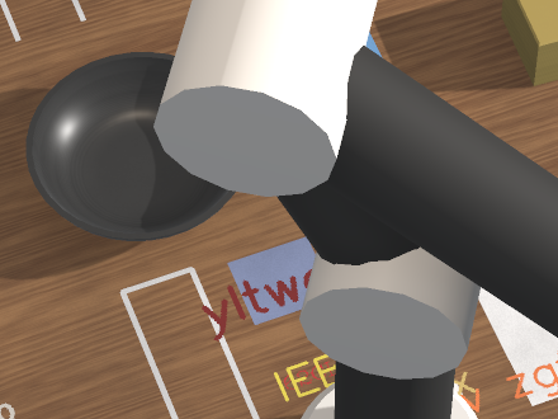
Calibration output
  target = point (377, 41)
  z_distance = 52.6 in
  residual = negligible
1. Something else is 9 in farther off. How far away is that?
61.6 in
